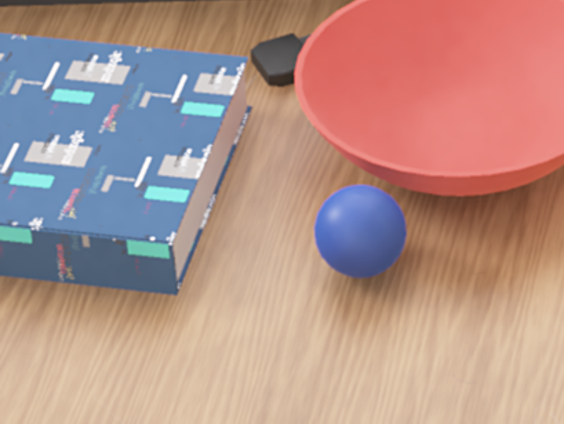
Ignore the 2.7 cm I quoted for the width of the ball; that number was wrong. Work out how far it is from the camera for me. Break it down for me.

True size: about 3.9 cm
Endpoints: (315, 231), (406, 231)
Size in pixels = 406 - 315 = 91 px
Focal length: about 2680 px
Depth = focal length * true size / size in pixels = 2680 * 3.9 / 91 = 114.9 cm
